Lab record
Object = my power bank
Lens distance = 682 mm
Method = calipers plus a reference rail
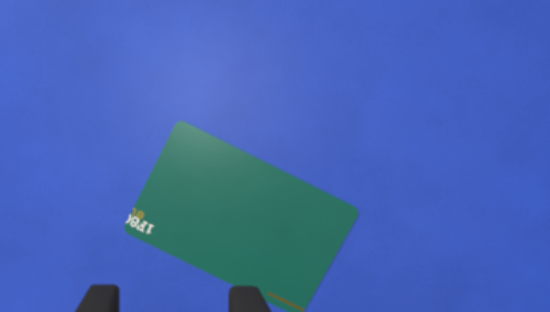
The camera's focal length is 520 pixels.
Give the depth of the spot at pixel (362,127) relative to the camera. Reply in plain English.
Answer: The camera sees the spot at pixel (362,127) at a depth of 224 mm.
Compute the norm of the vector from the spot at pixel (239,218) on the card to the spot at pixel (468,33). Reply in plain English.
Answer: As the crow flies, the spot at pixel (239,218) on the card to the spot at pixel (468,33) is 119 mm.
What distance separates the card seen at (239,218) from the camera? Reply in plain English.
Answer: Relative to the camera, the card seen at (239,218) sits at a depth of 222 mm.
